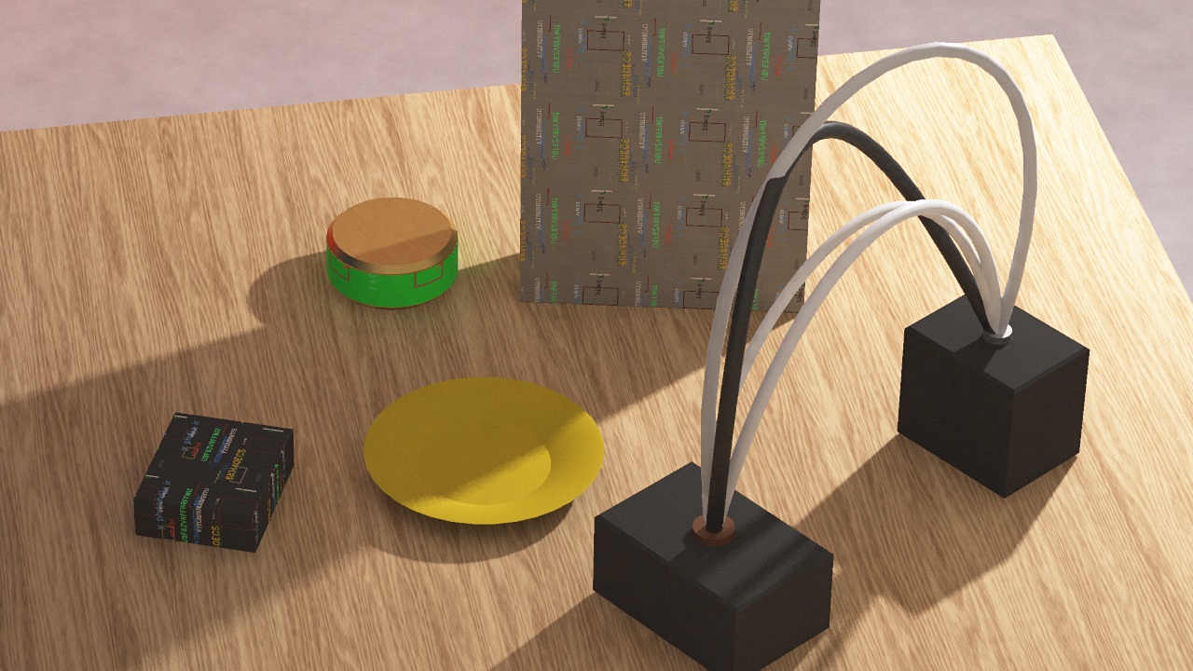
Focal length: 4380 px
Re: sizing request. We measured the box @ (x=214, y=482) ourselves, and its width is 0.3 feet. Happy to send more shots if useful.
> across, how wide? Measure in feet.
0.3 feet
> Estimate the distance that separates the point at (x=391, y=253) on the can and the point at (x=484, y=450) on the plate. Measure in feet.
approx. 0.7 feet
